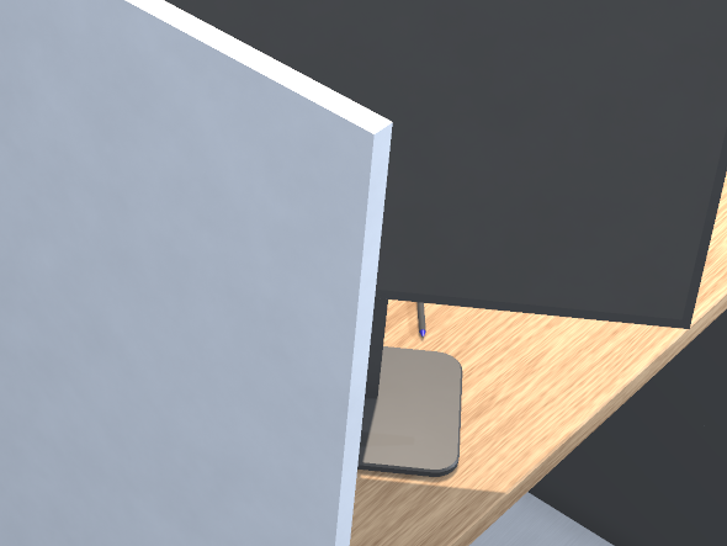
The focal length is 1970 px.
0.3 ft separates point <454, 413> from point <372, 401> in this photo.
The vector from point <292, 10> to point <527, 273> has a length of 1.3 ft.
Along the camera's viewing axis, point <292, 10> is 6.2 ft out.
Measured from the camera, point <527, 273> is 6.8 ft away.
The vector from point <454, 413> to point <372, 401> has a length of 0.3 ft.
